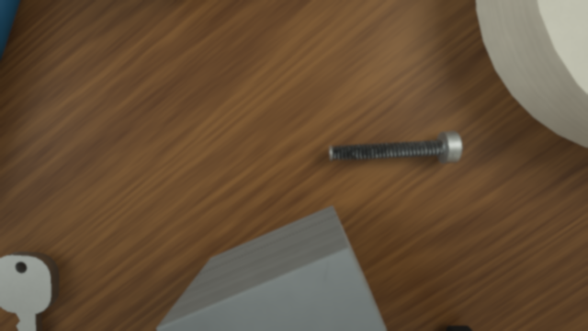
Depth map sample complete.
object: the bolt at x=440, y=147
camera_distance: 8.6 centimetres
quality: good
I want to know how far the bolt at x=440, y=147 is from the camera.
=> 8.6 centimetres
